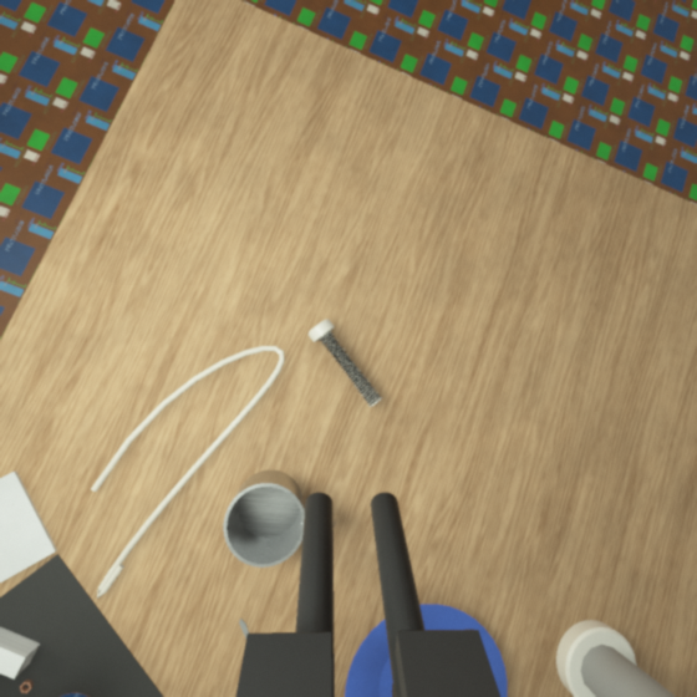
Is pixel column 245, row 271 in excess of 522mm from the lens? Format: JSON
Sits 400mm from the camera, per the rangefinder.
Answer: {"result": false}
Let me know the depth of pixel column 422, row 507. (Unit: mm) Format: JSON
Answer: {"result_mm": 395}
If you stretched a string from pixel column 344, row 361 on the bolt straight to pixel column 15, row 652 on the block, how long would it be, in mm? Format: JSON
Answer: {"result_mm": 321}
